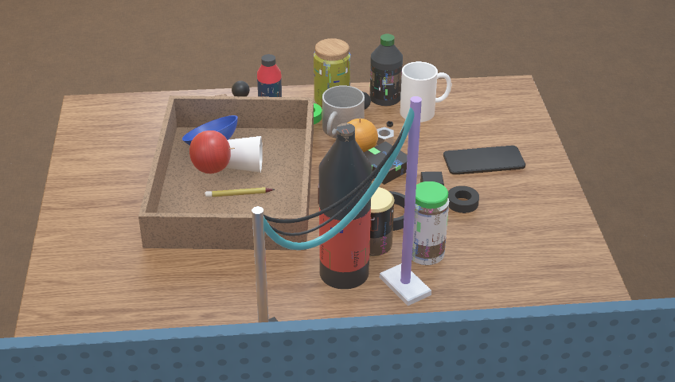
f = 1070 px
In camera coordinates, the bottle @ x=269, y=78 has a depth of 2.27m.
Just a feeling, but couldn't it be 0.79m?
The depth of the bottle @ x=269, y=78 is 2.27m.
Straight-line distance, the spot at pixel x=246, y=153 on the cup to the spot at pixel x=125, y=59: 1.79m.
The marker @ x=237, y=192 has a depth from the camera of 2.07m.
